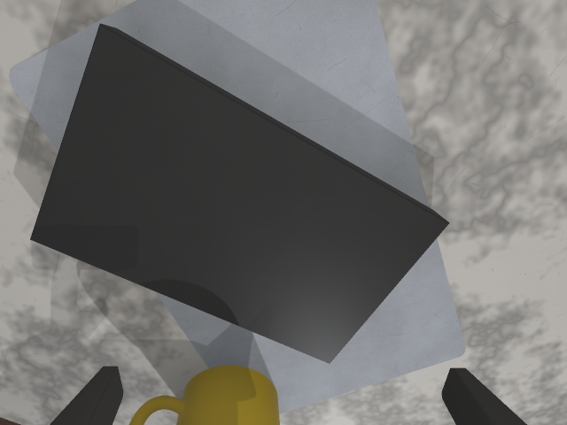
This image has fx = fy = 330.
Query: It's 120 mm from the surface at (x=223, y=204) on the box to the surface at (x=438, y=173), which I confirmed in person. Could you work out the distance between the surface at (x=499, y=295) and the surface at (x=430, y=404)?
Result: It comes to 106 mm.
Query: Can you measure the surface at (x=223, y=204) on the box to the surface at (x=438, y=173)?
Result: Using the given value, 120 mm.
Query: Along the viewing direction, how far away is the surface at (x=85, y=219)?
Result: That's 163 mm.
